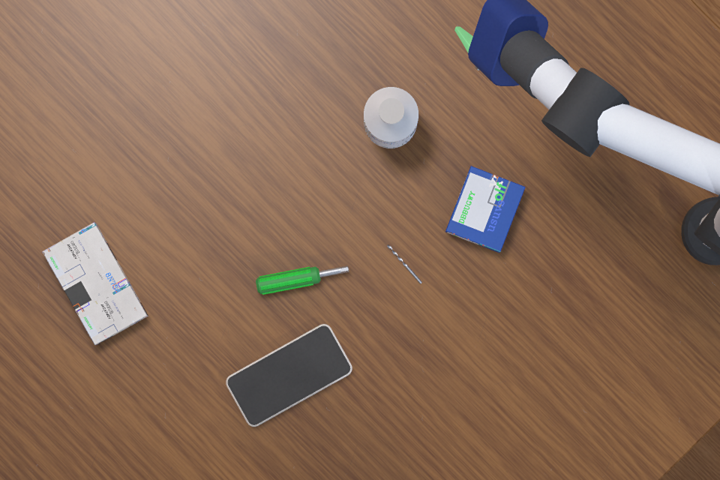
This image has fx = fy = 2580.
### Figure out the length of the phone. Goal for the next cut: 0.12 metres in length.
About 0.14 metres.

